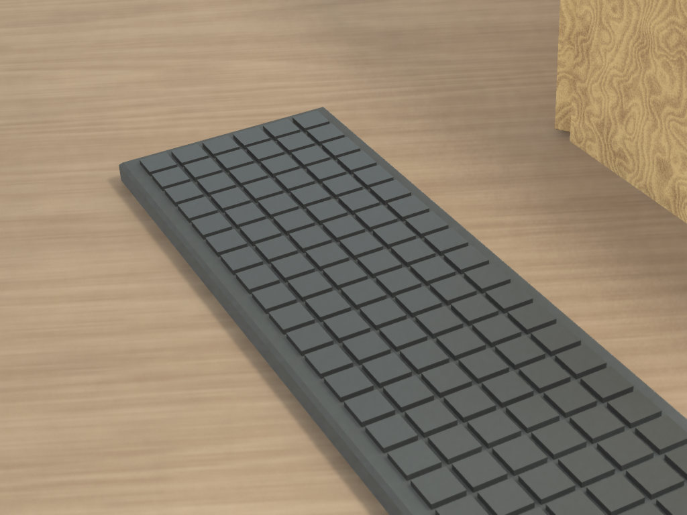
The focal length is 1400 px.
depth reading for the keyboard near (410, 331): 63.5 centimeters.
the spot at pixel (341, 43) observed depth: 94 centimeters.
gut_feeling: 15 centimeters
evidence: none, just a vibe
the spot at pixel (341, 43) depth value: 94 centimeters.
